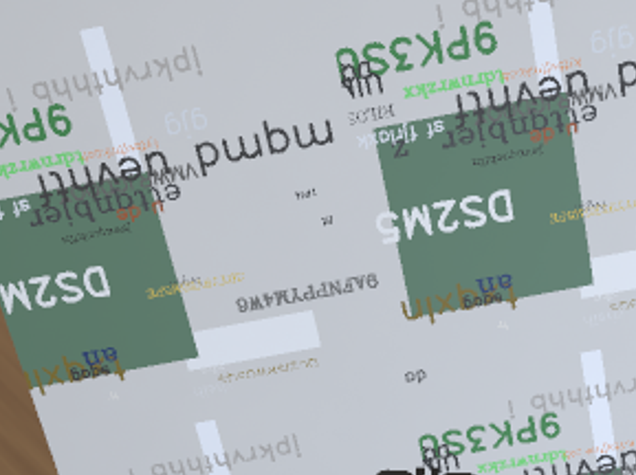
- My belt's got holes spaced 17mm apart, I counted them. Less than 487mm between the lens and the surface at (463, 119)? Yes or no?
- Yes.
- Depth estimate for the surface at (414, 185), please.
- 327mm.
